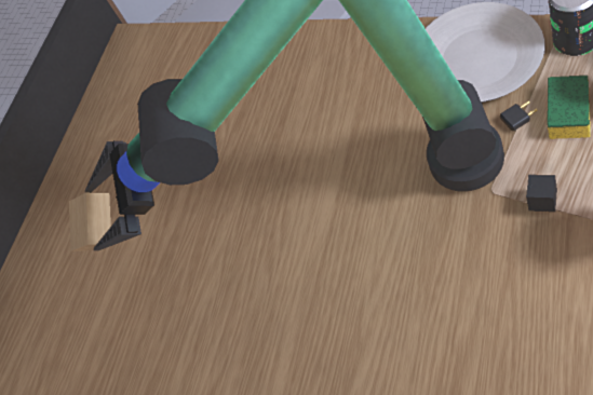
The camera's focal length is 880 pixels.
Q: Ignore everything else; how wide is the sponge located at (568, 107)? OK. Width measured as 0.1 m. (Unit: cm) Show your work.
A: Real size = 10.0 cm, as given
Answer: 10.0 cm
